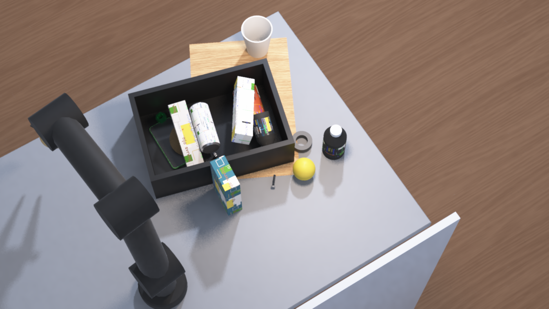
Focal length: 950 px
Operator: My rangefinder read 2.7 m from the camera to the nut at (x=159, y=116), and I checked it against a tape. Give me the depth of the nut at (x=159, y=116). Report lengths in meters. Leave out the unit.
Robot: 2.7
